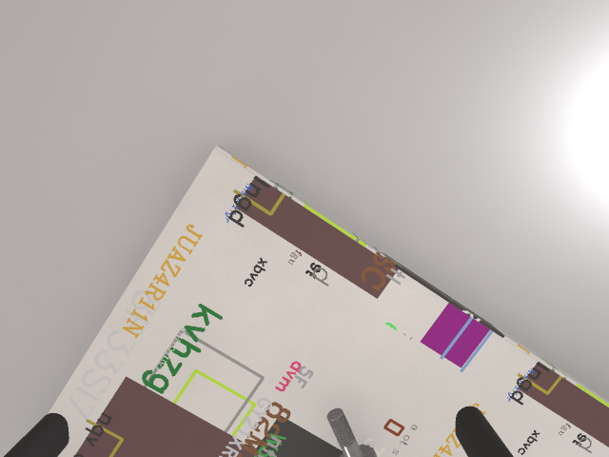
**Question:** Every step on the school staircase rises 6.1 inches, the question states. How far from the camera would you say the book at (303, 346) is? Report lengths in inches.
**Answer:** 6

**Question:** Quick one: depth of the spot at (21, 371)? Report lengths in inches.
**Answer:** 6.4

